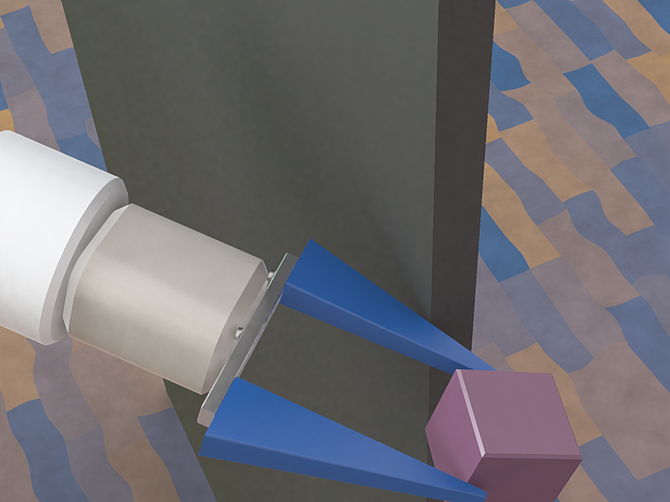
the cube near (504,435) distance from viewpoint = 0.438 metres
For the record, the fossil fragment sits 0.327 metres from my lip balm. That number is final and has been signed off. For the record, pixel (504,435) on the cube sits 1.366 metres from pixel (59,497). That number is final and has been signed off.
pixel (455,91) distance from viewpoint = 0.399 metres
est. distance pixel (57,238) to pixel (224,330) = 0.067 metres
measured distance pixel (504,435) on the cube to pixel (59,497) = 1.366 metres
